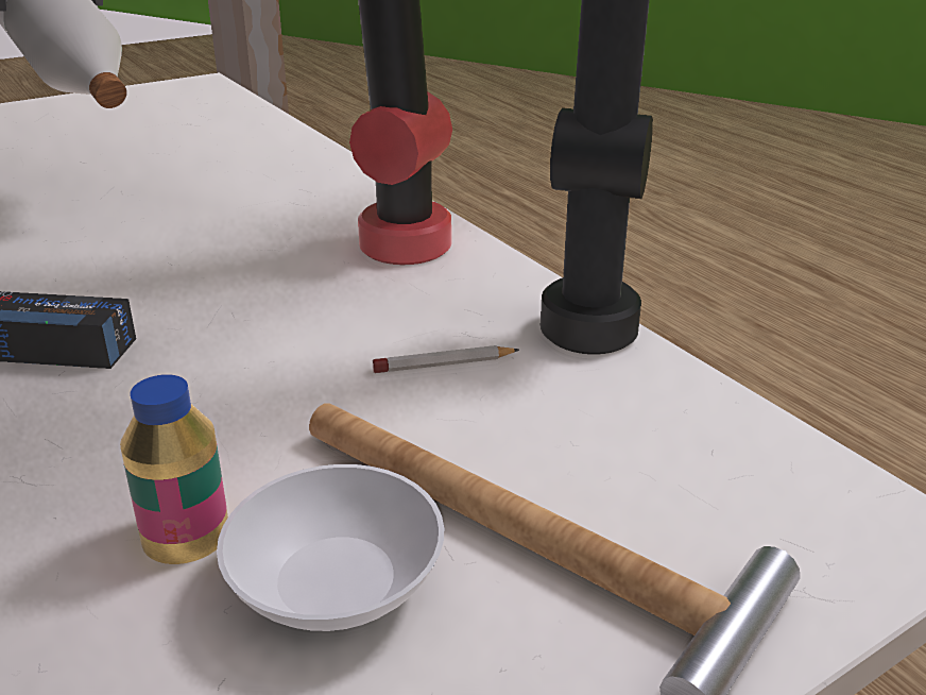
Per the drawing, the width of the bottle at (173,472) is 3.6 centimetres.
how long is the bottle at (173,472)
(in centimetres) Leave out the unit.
8.1
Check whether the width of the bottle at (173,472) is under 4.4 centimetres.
Yes
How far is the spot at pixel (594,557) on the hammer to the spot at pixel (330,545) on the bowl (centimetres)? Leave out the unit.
11.2
